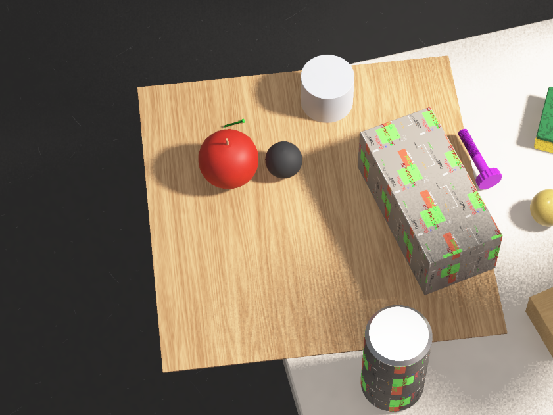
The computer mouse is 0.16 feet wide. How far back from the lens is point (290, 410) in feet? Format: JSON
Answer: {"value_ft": 8.6}
